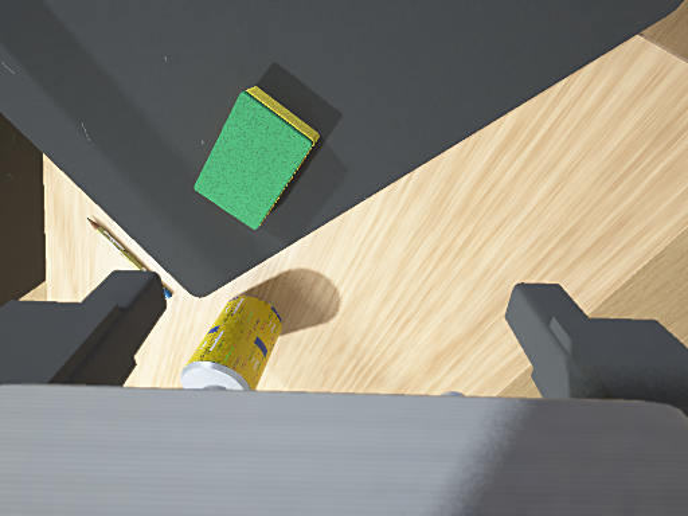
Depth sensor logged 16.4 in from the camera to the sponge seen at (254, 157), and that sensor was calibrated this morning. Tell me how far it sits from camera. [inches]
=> The stated value is 16.4 in.
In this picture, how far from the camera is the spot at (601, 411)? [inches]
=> The depth is 2.5 in.
